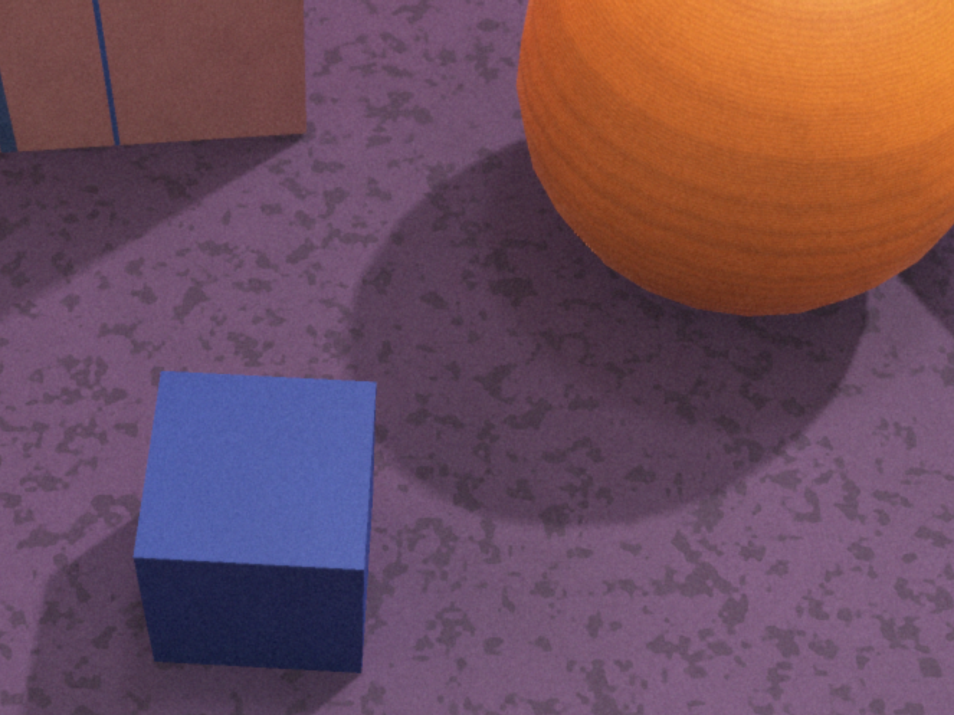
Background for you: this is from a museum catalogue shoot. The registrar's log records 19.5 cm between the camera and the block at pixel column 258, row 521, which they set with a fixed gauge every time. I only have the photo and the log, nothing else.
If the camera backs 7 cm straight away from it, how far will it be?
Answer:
26.5 cm
